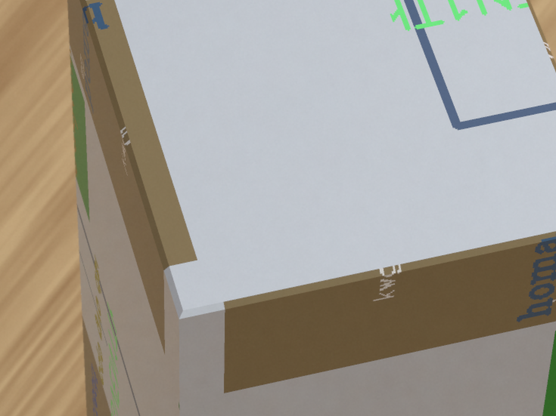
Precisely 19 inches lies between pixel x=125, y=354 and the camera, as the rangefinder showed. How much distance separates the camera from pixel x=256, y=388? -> 17.3 inches
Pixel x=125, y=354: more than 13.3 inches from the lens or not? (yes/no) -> yes
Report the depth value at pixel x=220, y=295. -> 16.7 inches
